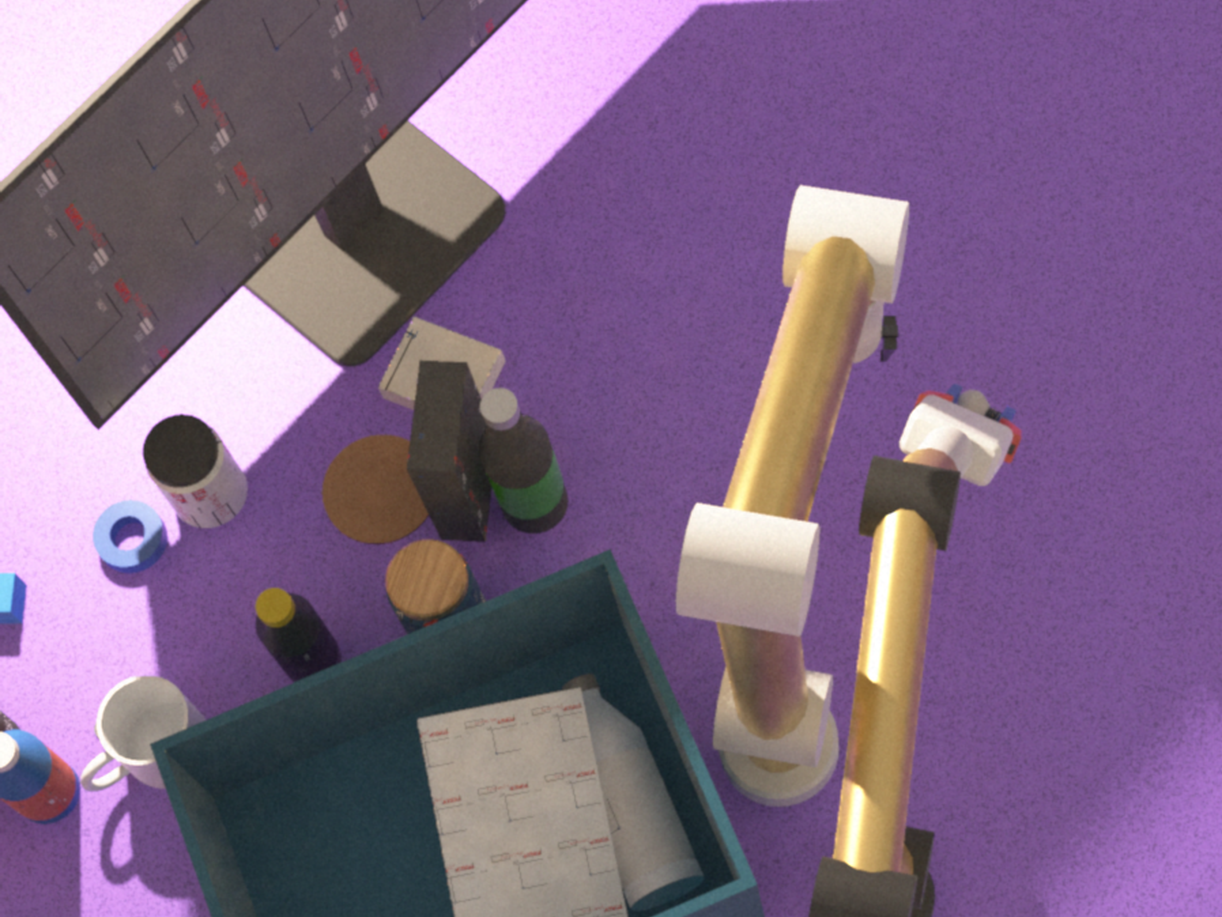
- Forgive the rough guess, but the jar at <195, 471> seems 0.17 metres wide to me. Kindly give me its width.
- 0.07 metres
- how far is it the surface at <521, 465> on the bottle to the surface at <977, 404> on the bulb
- 0.39 metres
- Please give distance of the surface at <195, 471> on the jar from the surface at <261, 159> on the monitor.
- 0.27 metres
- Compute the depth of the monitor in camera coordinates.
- 2.21 metres
